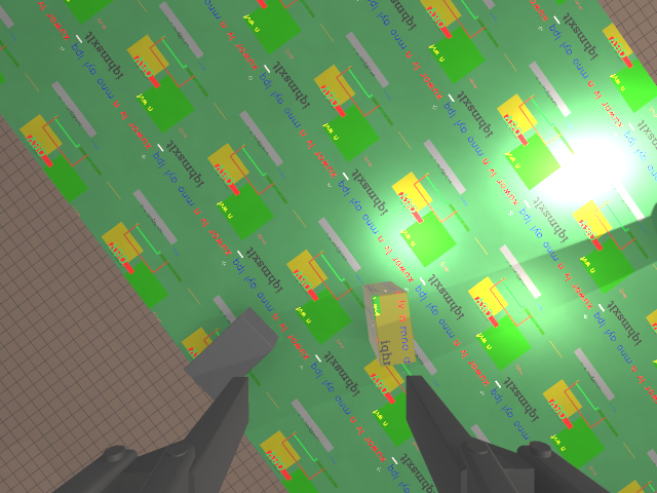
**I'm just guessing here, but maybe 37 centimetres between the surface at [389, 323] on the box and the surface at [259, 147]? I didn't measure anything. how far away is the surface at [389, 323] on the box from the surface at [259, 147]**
25.3 centimetres

